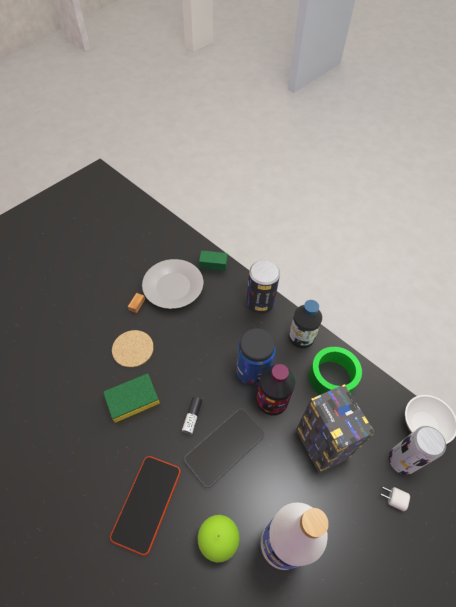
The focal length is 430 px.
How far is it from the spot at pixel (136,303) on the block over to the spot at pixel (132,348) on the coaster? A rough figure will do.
4 in.
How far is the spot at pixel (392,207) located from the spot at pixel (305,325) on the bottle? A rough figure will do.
66 in.
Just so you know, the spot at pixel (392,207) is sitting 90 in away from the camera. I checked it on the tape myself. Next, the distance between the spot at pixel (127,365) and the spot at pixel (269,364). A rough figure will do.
12 in.
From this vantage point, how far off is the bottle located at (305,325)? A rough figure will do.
35 in.
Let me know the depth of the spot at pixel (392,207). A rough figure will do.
90 in.
